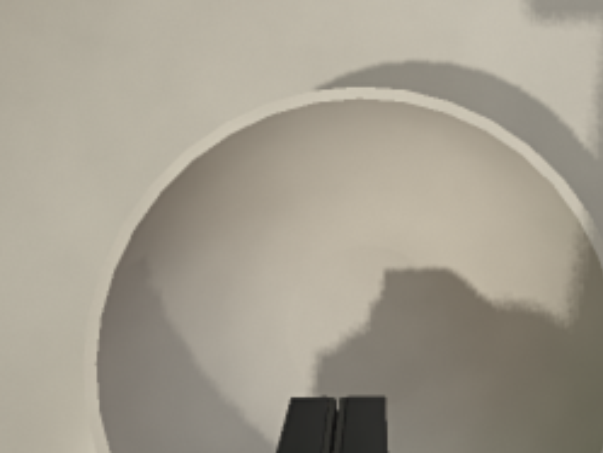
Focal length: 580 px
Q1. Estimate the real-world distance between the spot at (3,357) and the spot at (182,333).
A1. roughly 66 millimeters

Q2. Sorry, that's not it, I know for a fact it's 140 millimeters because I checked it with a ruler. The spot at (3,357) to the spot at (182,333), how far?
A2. 140 millimeters

